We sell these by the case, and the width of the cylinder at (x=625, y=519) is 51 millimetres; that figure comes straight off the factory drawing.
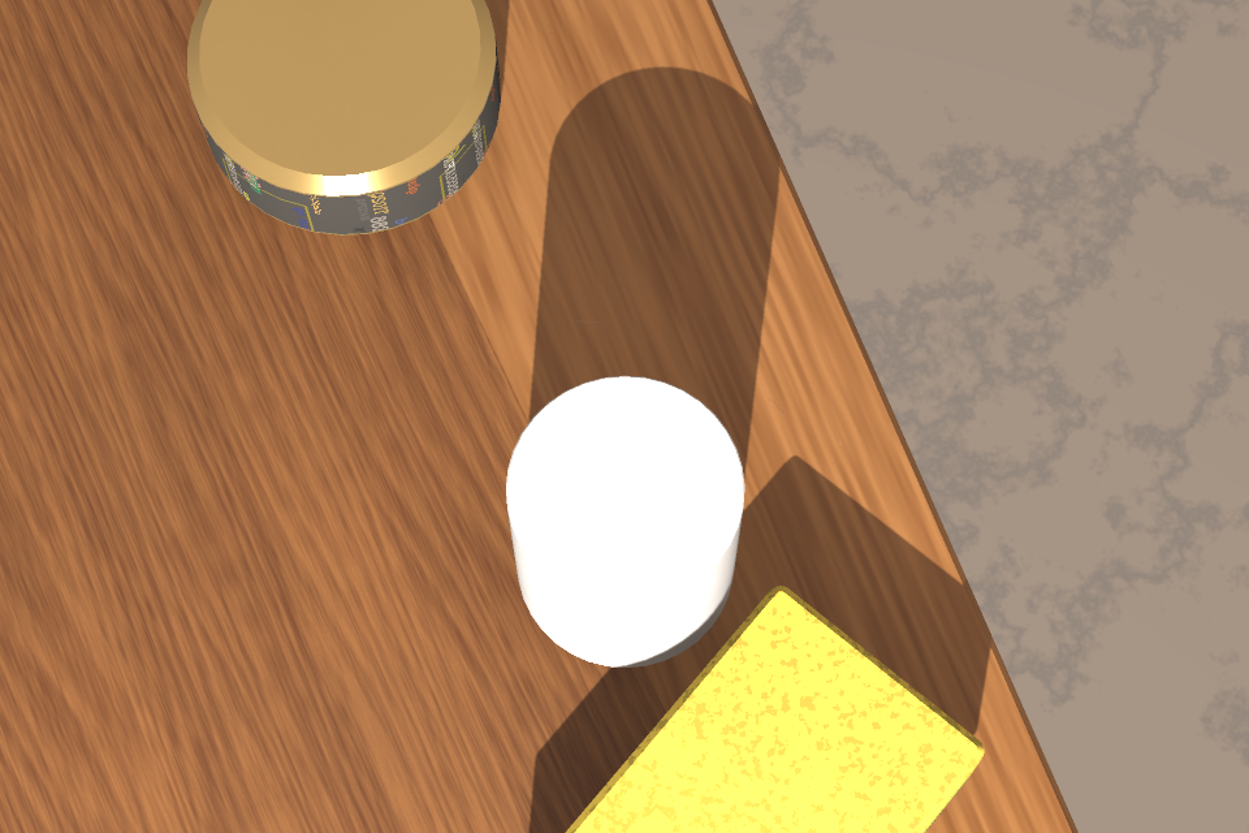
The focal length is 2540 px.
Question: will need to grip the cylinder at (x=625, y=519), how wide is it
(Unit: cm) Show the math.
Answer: Real span ≈ 5.1 cm (given)
No estimate is needed, so the answer is 5.1 cm.
